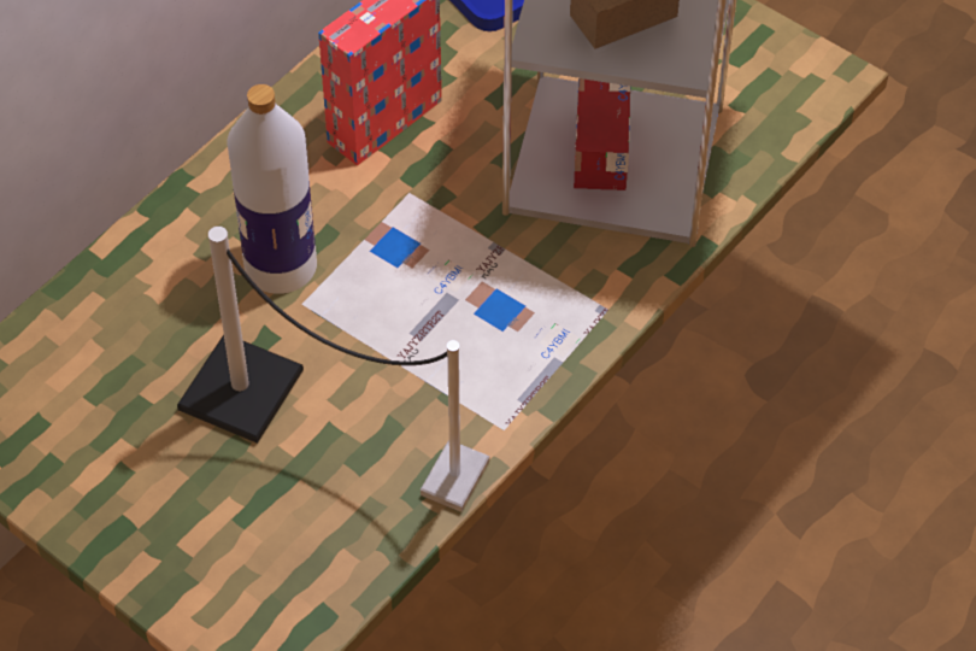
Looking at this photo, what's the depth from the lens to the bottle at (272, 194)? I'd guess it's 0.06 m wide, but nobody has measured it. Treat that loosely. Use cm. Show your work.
Physical size ≈ 8.6 cm
Edges: (233, 193), (309, 183)
Size in pixels = sqrt((309 - 233)^2 + (193 - 183)^2) = 77 px
Focal length ≈ 2270 px
Distance = focal length * physical size / size in pixels = 2270 * 8.6 / 77 = 253.5 cm
